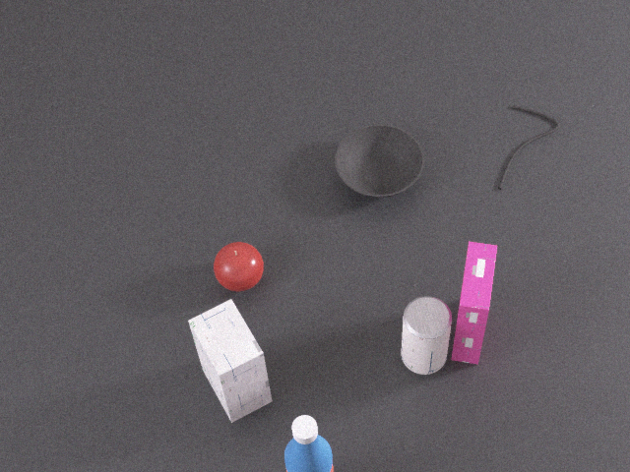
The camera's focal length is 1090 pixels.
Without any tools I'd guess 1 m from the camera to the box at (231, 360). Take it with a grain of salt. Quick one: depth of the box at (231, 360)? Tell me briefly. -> Around 1.42 m.
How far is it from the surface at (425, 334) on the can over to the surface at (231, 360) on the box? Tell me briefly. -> Somewhere around 0.26 m.
